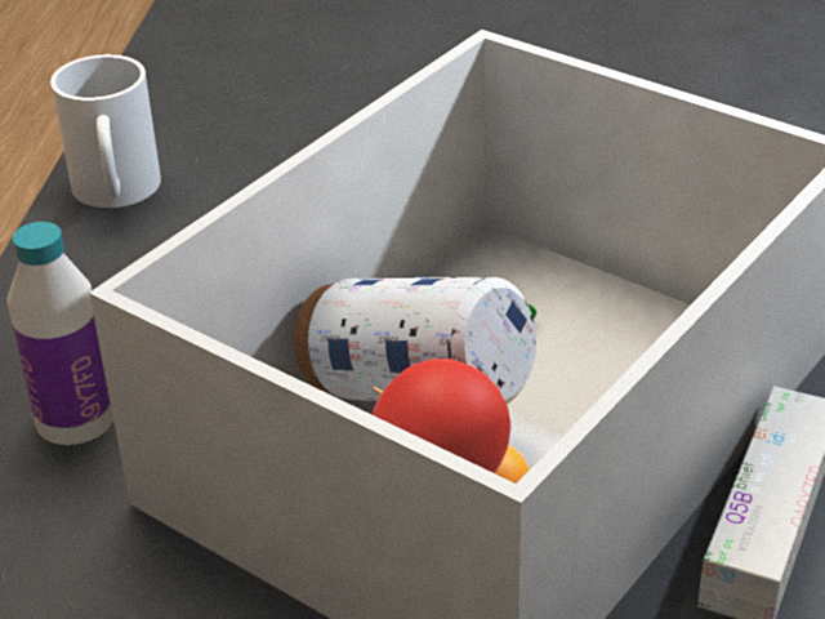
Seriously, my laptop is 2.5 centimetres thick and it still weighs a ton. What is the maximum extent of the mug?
~12.6 centimetres

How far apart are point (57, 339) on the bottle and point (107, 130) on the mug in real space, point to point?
~27.2 centimetres

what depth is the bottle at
~98.5 centimetres

